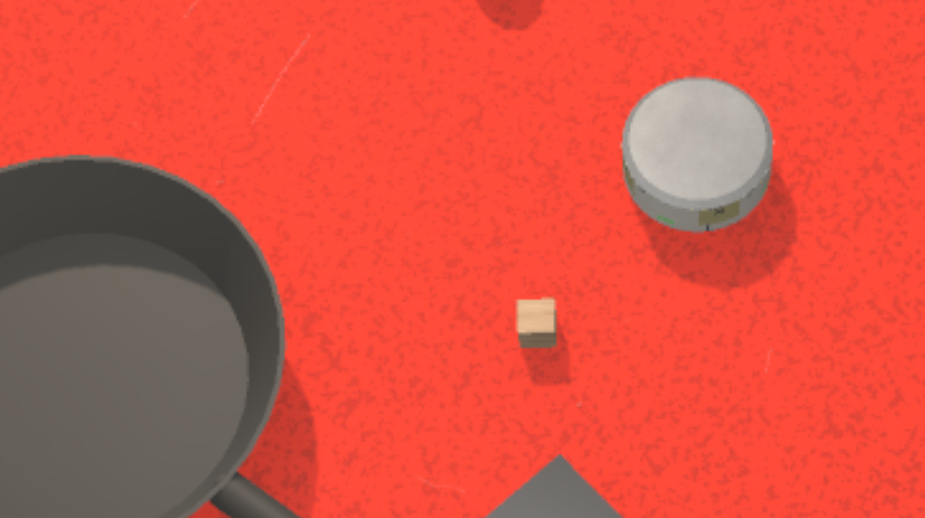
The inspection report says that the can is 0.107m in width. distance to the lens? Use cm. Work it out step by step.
Physical span ≈ 10.7 cm, as given
Edge pixels: (623, 153), (771, 153)
Span in pixels = 771 − 623 = 148 px
Focal length ≈ 2180 px
Depth = focal length × physical span ÷ span in pixels = 2180 × 10.7 ÷ 148 = 157.6 cm
